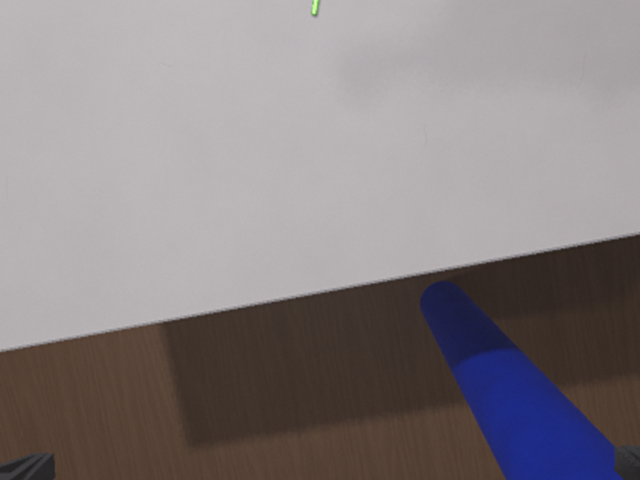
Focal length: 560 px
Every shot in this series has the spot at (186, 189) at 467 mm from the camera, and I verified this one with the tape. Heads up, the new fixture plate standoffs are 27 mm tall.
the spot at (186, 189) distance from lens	467 mm
